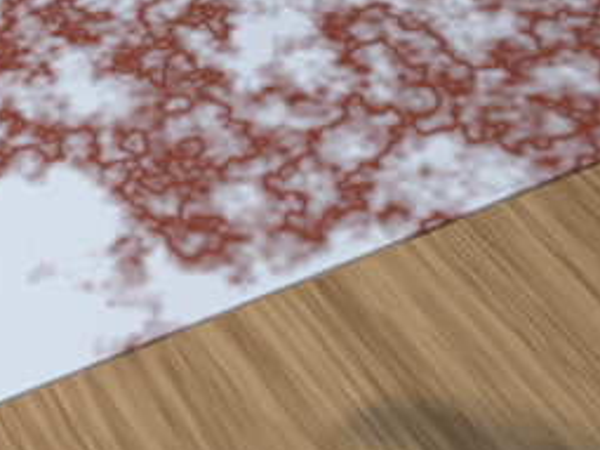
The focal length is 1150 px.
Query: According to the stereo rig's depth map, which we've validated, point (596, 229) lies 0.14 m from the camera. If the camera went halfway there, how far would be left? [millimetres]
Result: 70 mm
